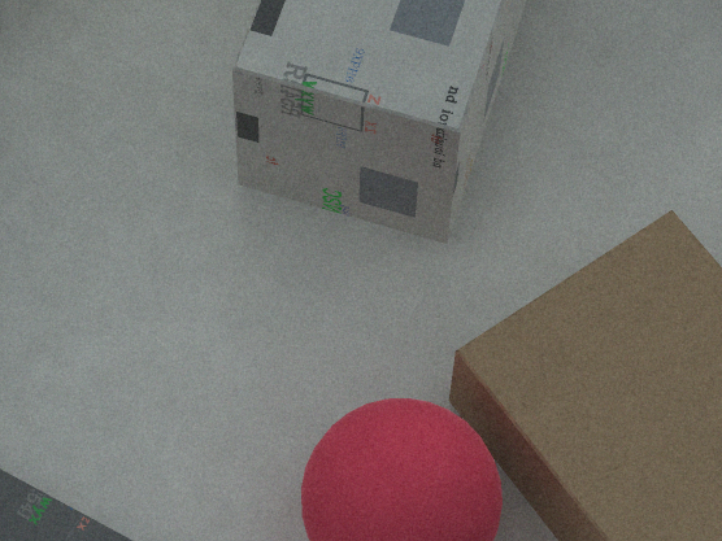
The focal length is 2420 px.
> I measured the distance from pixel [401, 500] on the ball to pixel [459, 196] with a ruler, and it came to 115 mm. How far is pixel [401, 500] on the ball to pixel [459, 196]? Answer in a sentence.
It's 115 mm, as stated.
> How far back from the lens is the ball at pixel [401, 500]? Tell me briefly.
Depth: 612 mm.
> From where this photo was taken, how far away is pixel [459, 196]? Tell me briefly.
694 mm from the camera.
